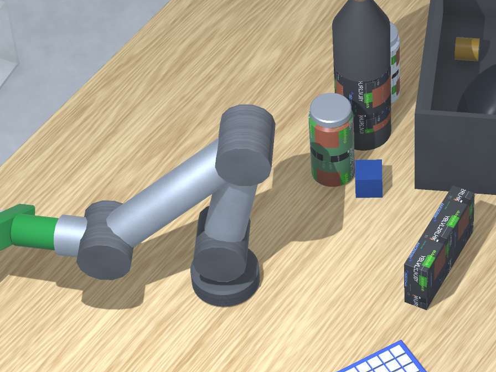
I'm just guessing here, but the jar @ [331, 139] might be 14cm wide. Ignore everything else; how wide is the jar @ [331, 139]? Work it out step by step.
Depth ≈ 315.9 cm
Opposite edges: (309, 140), (354, 139)
Apparent size = √((354 - 309)² + (140 - 139)²) = 45 px
Focal length ≈ 2070 px
True size = depth × apparent size / focal length = 315.9 × 45 / 2070 = 6.9 cm
